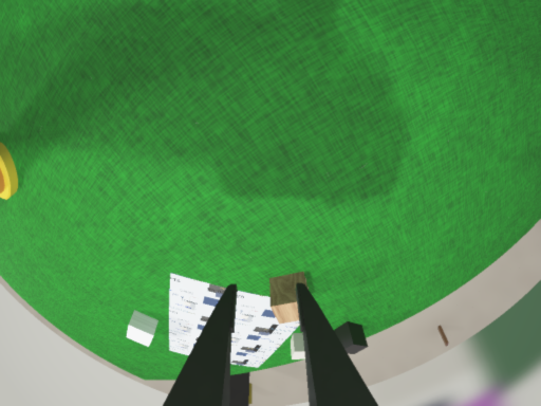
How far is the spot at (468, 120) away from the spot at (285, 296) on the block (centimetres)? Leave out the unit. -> 28.6
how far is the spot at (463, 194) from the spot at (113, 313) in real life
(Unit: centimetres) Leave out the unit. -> 60.6
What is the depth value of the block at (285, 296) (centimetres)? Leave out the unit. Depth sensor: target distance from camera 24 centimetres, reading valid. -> 24
